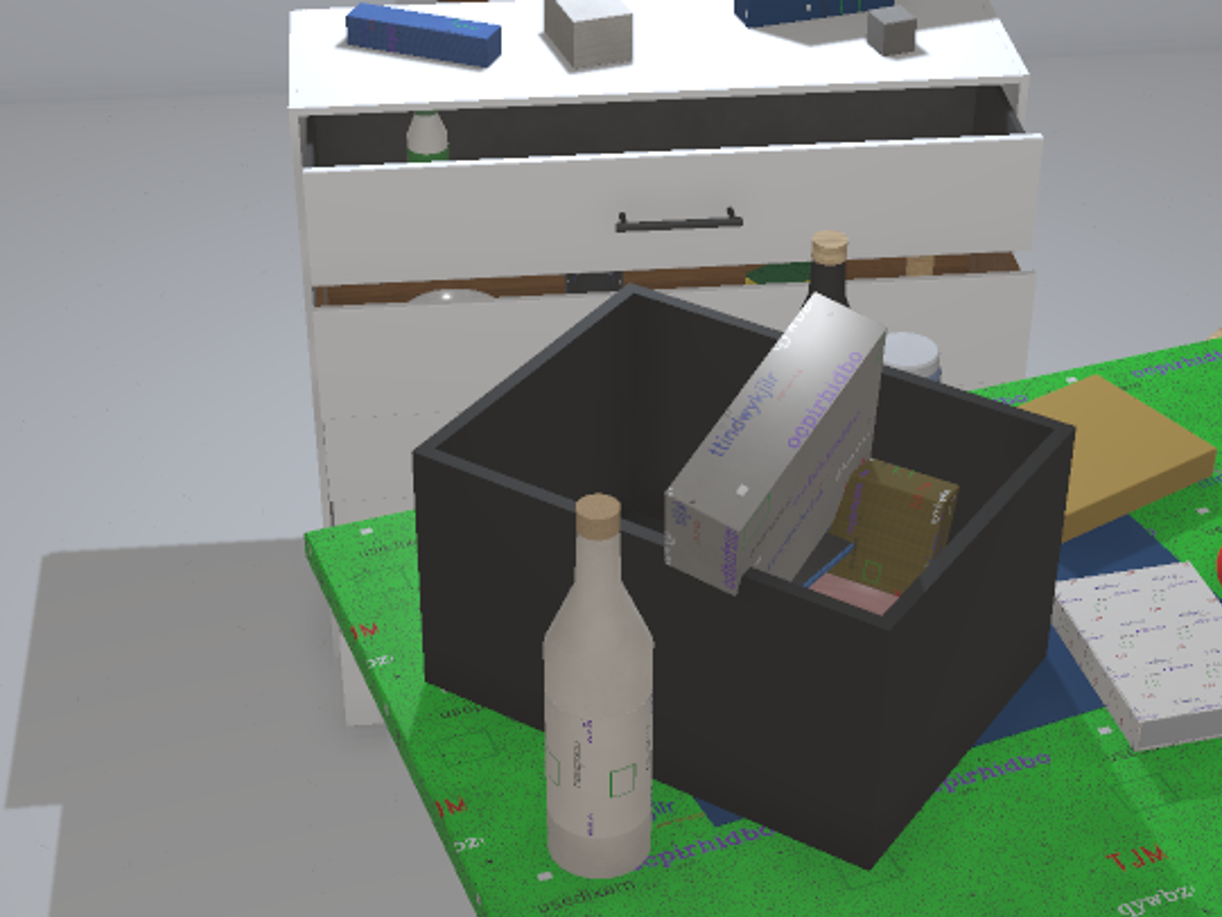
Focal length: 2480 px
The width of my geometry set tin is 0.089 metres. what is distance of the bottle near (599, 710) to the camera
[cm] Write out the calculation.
Physical size: about 7.3 cm
Opposite edges: (545, 686), (651, 686)
Apparent size = 651 - 545 = 106 px
Depth = focal length * physical size / apparent size = 2480 * 7.3 / 106 = 170.8 cm
